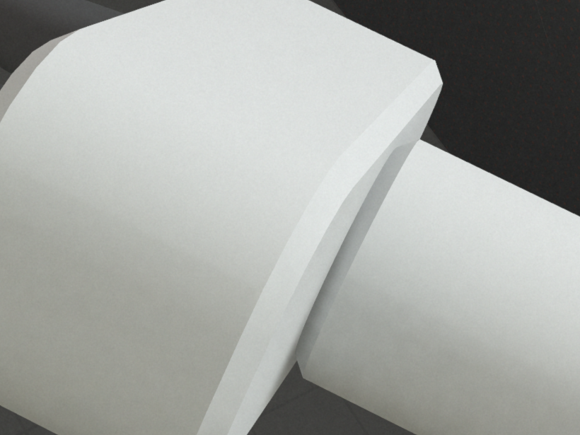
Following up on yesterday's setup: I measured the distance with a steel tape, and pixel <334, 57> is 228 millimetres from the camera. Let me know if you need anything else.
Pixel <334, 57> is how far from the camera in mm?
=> 228 millimetres.
